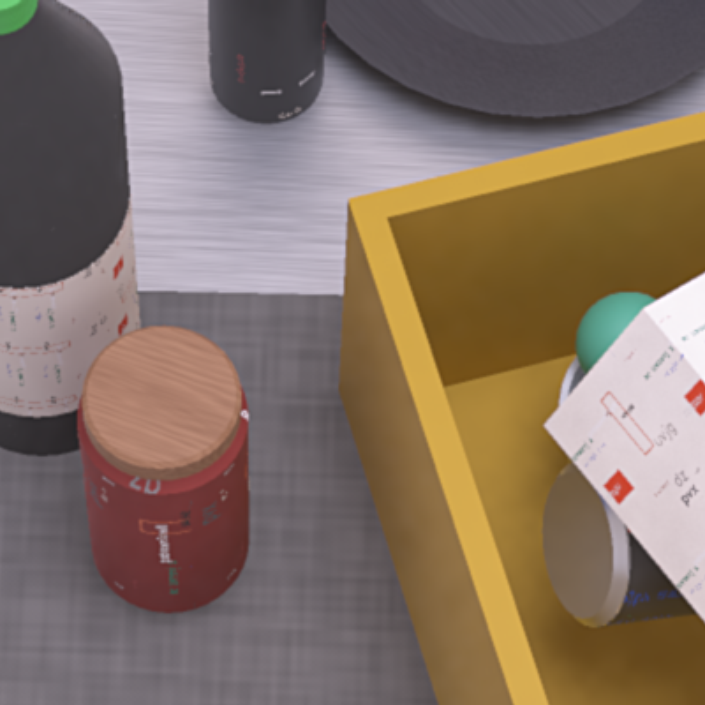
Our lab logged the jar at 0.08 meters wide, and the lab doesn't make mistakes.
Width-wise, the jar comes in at 0.08 meters.
